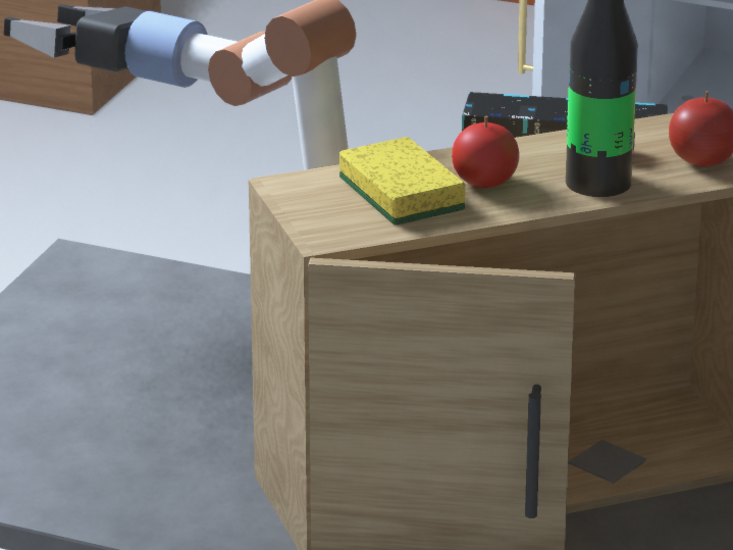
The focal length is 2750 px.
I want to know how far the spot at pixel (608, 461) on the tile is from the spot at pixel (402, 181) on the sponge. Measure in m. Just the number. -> 0.39
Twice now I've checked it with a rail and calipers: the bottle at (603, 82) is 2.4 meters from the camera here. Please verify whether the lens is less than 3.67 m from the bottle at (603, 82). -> yes
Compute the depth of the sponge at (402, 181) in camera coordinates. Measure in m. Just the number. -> 2.42
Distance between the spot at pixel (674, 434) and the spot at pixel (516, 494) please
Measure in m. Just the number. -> 0.31
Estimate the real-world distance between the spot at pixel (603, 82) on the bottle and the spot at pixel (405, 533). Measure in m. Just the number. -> 0.44
